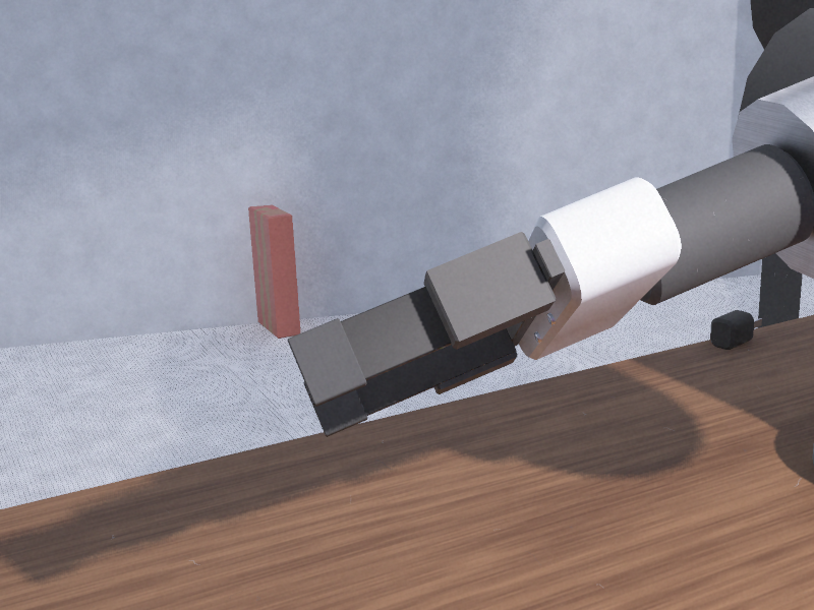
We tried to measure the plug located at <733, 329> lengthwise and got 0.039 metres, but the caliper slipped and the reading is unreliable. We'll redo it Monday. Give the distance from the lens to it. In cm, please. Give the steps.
True size ~ 4.0 cm
Endpoints: (710, 339), (753, 319)
Size in the image = sqrt((753 - 710)**2 + (339 - 319)**2) = 47 px
Focal length ~ 1030 px
Distance = focal length * true size / size in the image = 1030 * 4.0 / 47 = 87.7 cm
